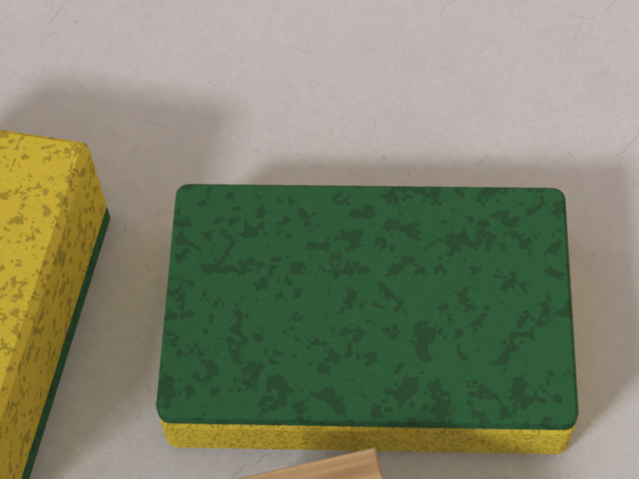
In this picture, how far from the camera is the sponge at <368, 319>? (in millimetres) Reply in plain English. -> That's 382 mm.
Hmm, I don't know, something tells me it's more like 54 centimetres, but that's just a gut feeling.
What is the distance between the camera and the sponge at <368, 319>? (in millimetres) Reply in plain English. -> It's about 382 mm away.
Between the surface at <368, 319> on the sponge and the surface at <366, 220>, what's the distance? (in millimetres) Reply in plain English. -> 31 mm or so.
